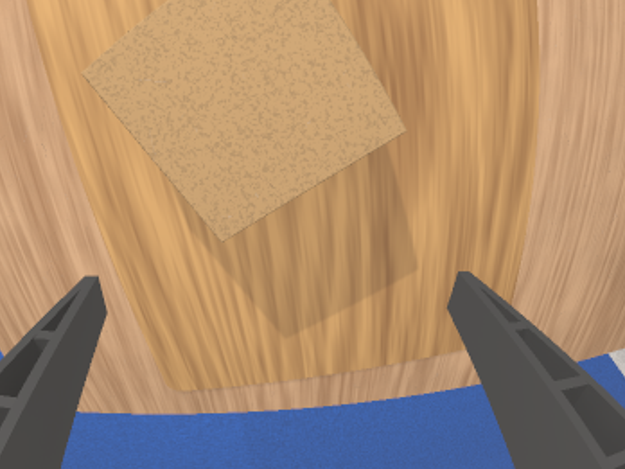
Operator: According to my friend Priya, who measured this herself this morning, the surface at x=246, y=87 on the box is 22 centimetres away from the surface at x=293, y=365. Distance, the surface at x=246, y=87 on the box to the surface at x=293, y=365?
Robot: 22 centimetres.
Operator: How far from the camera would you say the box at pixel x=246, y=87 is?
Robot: 15.6 centimetres.
